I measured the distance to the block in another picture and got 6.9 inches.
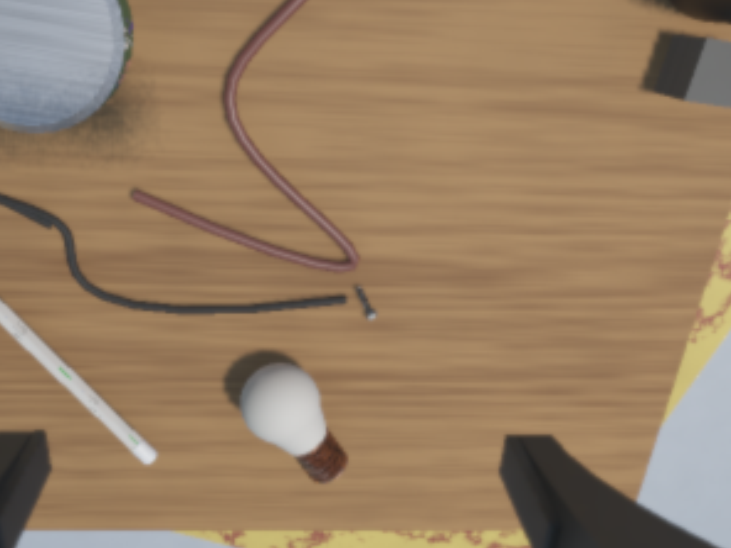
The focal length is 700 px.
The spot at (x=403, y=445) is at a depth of 17.1 inches.
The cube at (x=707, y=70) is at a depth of 13.6 inches.
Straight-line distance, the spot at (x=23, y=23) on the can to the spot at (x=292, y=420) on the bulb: 8.8 inches.
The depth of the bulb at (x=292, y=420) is 14.4 inches.
